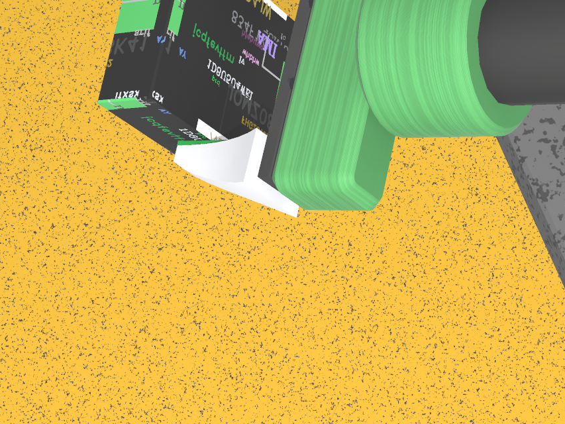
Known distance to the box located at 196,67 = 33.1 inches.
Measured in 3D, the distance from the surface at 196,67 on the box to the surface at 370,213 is 44.1 inches.
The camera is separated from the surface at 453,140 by 77.4 inches.
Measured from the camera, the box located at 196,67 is 33.1 inches away.
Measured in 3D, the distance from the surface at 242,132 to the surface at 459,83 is 6.8 inches.
